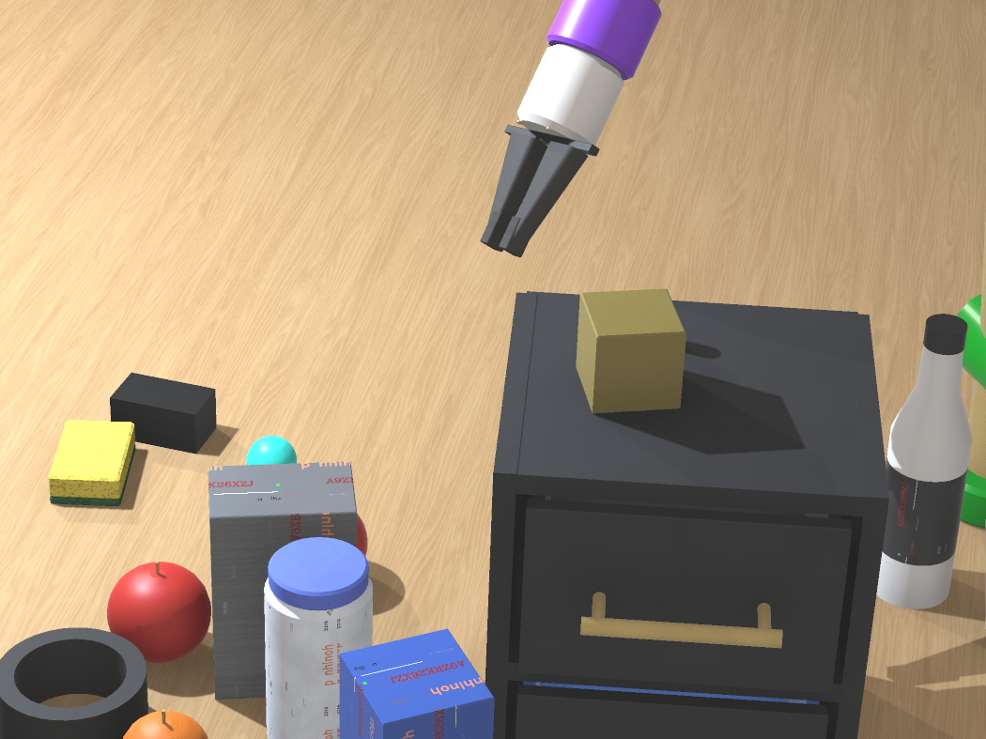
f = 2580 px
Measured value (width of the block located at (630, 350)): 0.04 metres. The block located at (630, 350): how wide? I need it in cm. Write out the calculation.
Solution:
True size ~ 4.0 cm (your figure)
So the width is 4.0 cm.
